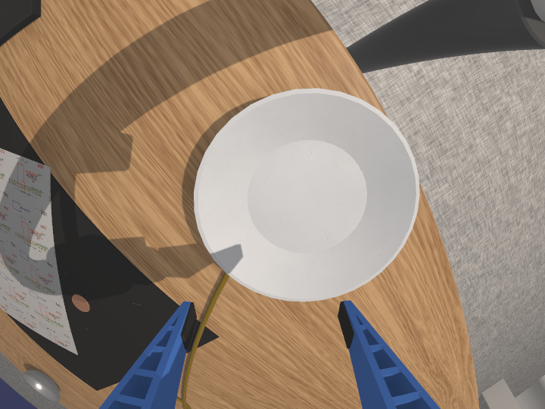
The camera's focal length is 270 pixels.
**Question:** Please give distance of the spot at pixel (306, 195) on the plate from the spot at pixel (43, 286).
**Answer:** About 33.1 centimetres.

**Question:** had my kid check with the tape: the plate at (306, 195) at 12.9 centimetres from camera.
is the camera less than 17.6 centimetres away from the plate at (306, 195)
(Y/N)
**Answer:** Y

